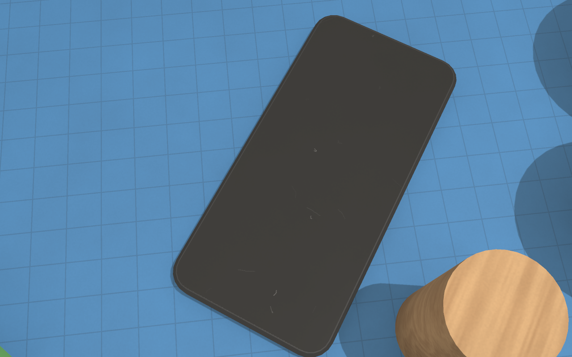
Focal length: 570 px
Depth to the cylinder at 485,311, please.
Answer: 17.4 cm
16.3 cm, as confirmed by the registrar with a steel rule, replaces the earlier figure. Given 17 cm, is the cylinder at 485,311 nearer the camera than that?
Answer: yes
